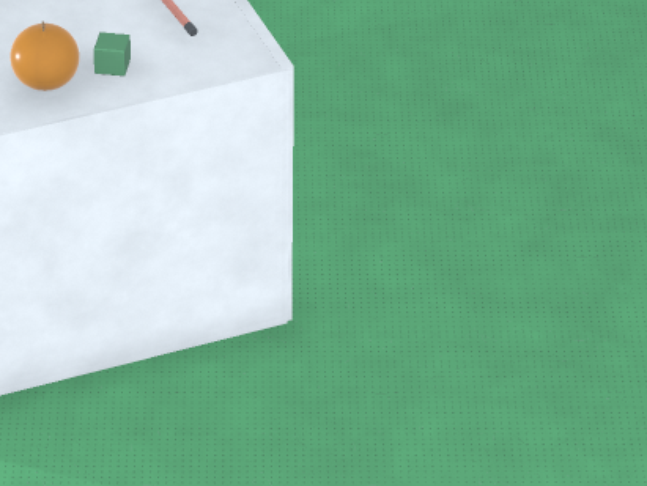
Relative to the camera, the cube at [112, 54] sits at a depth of 3.12 metres.
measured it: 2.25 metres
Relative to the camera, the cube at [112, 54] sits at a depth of 2.25 metres.
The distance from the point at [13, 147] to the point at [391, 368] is 0.35 metres.
